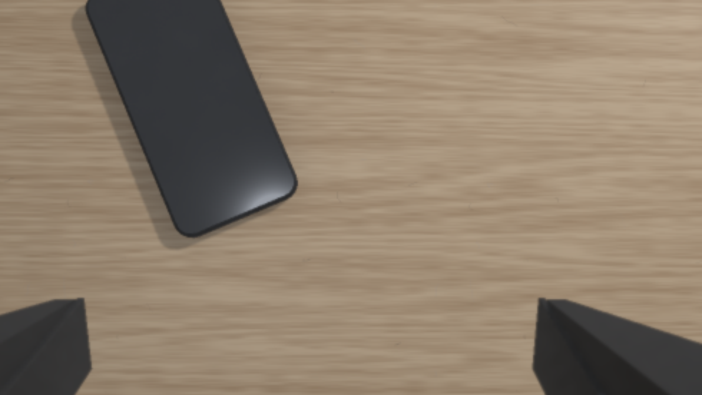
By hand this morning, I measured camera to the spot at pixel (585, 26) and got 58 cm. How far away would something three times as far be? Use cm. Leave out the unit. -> 174
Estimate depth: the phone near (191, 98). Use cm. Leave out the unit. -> 54.6
